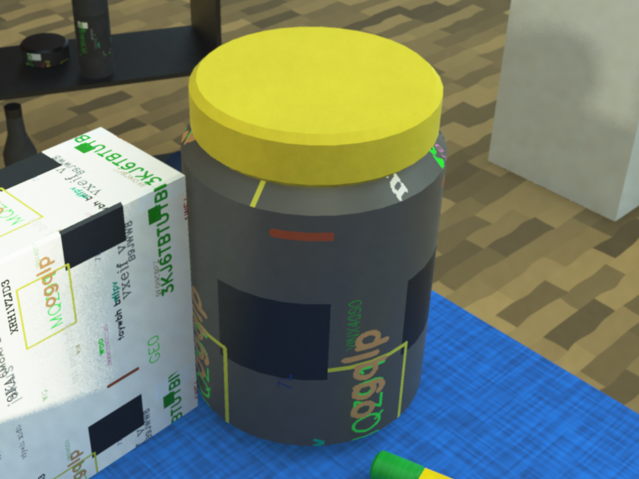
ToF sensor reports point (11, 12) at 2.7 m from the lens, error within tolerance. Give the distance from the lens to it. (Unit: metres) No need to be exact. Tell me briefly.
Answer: From what you told me, 2.7 m.
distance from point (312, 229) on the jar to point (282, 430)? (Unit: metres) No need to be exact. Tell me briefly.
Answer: 0.07 m
